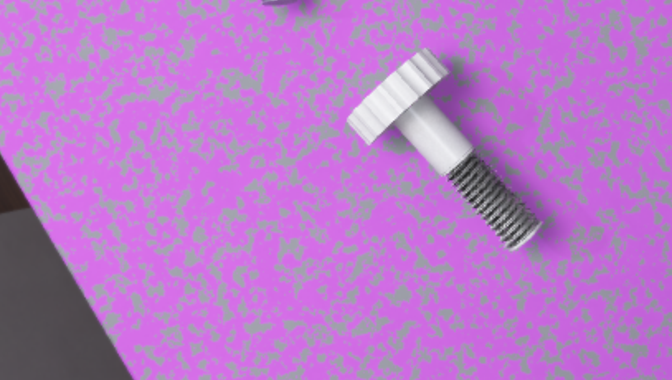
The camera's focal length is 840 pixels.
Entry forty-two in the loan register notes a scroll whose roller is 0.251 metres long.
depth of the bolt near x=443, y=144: 0.353 metres
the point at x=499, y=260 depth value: 0.387 metres
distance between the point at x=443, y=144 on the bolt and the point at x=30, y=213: 0.91 metres
